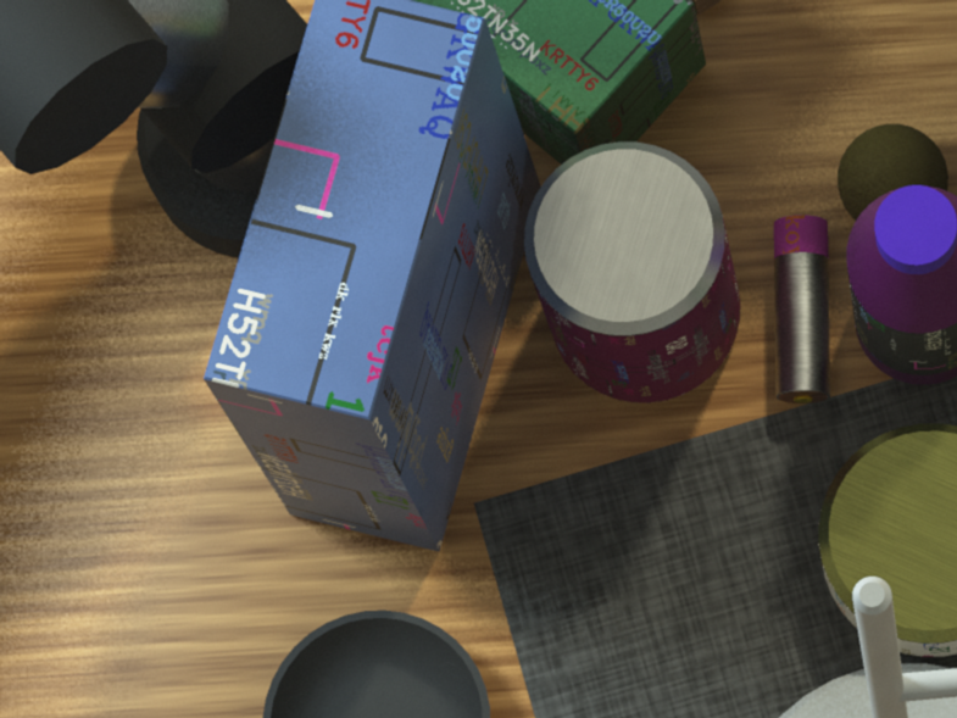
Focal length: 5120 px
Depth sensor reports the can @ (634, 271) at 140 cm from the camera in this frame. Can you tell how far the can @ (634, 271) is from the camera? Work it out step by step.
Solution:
Depth ≈ 140.0 cm (from the question)
So the depth is 140.0 cm.
